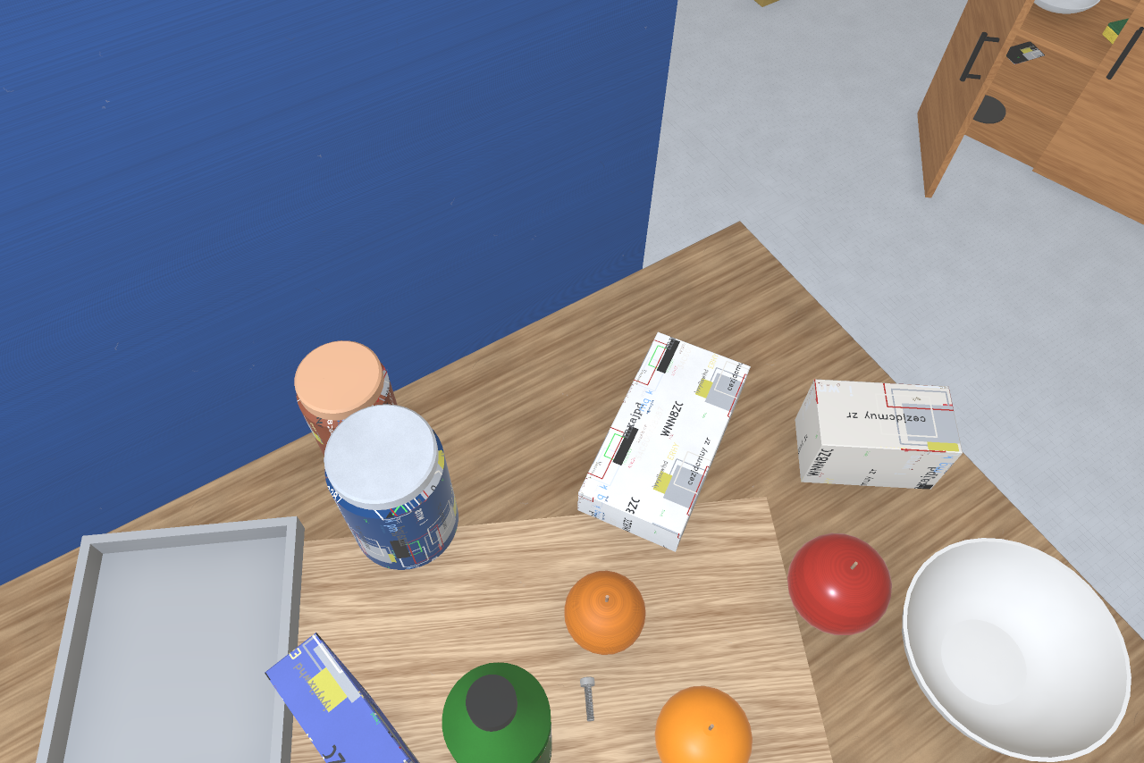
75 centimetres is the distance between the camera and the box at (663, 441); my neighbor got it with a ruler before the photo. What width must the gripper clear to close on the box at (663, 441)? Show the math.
Depth = 75.0 cm (from the question)
Edge pixels: (615, 419), (712, 459)
Size in the image = sqrt((712 - 615)^2 + (459 - 419)^2) = 105 px
Focal length: about 860 px
Physical size = depth * size in the image / focal length = 75.0 * 105 / 860 = 9.2 cm
